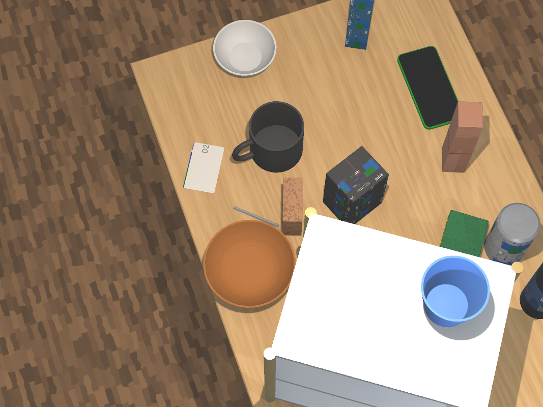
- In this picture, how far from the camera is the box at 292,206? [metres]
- 1.76 m
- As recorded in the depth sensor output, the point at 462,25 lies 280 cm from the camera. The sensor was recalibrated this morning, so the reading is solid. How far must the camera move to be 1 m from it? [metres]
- 1.8 m
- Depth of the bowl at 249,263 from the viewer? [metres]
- 1.77 m
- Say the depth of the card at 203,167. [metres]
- 1.84 m
